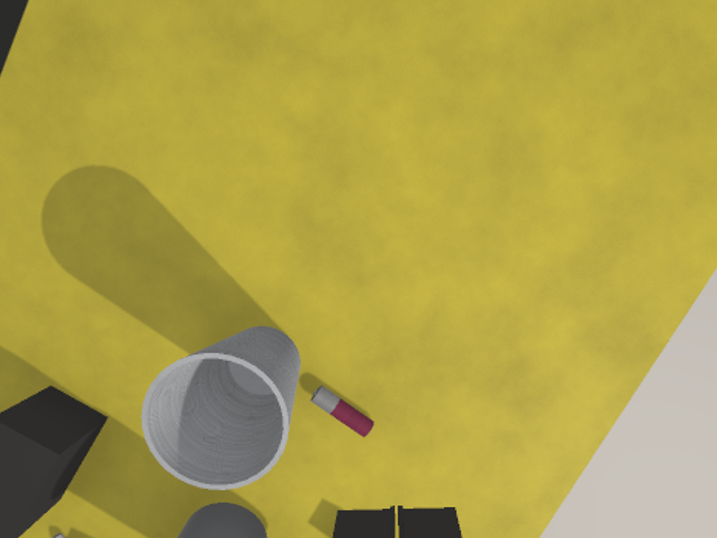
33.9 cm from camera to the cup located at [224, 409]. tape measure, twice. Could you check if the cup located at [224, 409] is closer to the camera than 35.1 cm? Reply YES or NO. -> YES
